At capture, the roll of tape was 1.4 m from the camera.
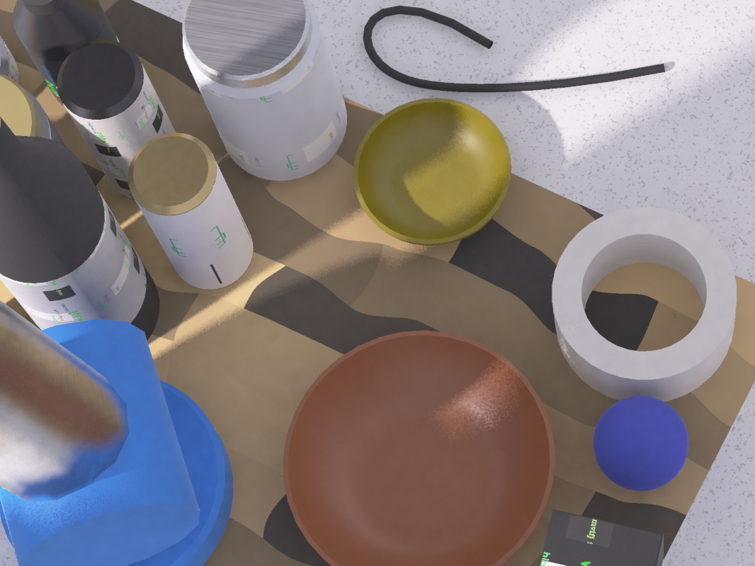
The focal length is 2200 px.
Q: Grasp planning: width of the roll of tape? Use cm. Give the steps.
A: Depth = 140.0 cm, as given
Edge pixels: (552, 304), (736, 304)
Size in the image = 736 - 552 = 184 px
Real size = depth * size in the image / focal length = 140.0 * 184 / 2200 = 11.7 cm
